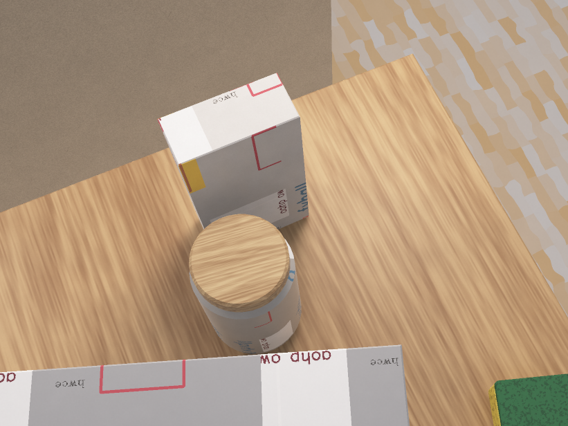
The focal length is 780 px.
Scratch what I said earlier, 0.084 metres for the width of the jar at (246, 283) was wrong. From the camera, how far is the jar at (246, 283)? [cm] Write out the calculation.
Actual span ≈ 7.1 cm
Edge pixels: (202, 308), (293, 258)
Span in pixels = sqrt((293 - 202)^2 + (308 - 258)^2) = 104 px
Depth = focal length * actual span / span in pixels = 780 * 7.1 / 104 = 53.2 cm
